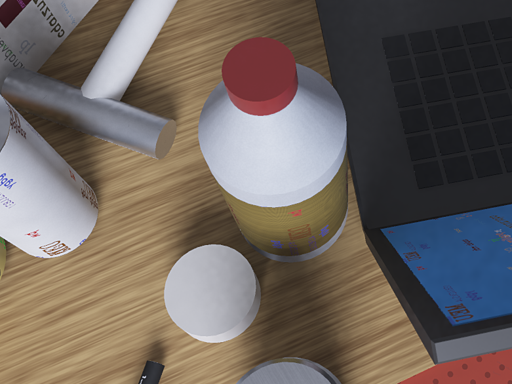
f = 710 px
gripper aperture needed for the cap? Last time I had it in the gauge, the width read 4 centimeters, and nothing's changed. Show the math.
True size ≈ 4.0 cm (given)
No estimate is needed, so the answer is 4.0 cm.
